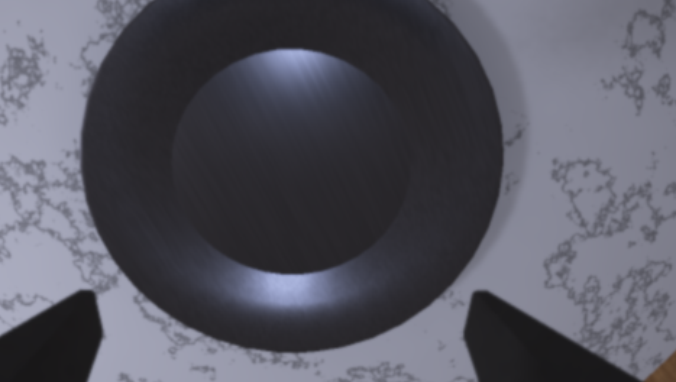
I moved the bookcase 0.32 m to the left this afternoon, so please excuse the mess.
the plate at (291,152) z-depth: 0.279 m
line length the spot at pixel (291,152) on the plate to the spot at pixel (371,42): 0.077 m
